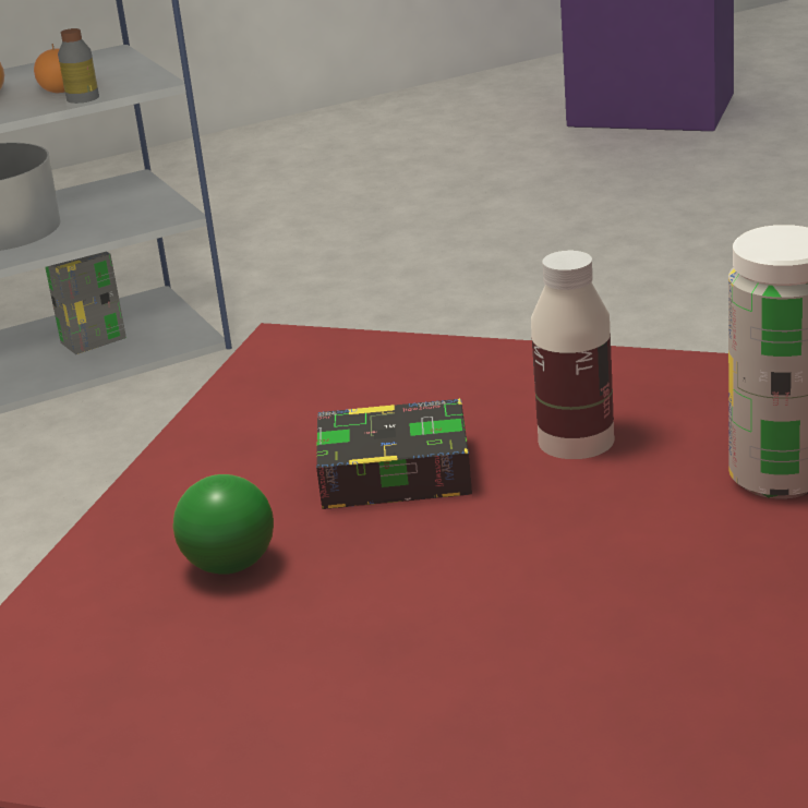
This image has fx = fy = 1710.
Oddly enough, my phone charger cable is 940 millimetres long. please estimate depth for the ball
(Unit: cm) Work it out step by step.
True span ≈ 5.4 cm
Endpoints: (179, 545), (267, 502)
Apparent span = √((267 - 179)² + (545 - 502)²) = 98 px
Depth = focal length · true span / apparent span = 1710 · 5.4 / 98 = 94.2 cm
